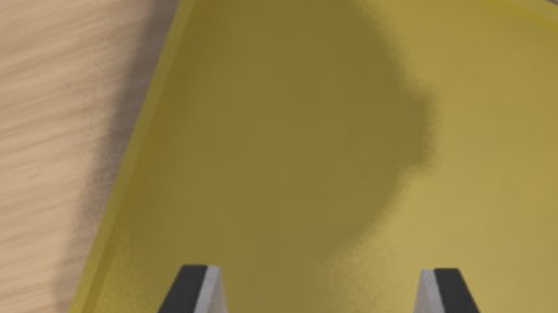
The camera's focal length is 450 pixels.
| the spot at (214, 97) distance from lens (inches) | 6.3 |
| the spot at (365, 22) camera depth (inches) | 5.8 |
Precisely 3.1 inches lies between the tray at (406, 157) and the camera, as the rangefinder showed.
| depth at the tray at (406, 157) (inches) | 3.1 |
